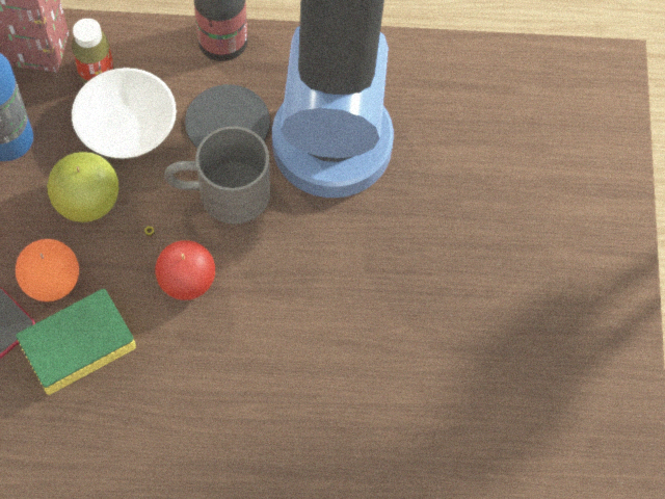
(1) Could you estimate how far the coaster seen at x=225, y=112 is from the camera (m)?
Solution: ~1.6 m
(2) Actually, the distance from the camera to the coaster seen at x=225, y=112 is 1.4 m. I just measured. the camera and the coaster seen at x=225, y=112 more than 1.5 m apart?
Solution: Nope
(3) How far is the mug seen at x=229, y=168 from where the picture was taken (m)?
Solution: ~1.4 m
